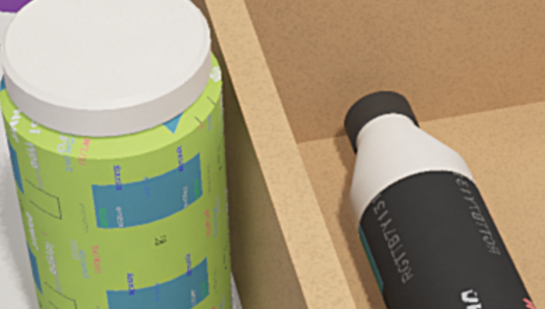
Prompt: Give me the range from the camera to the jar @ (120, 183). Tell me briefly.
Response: Its depth is about 0.47 m.

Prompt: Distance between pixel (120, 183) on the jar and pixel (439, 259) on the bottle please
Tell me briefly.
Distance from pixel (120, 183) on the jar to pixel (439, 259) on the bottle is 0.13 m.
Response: Straight line: 0.13 m.

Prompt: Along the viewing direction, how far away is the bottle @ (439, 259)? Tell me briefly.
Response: 0.54 m from the camera.

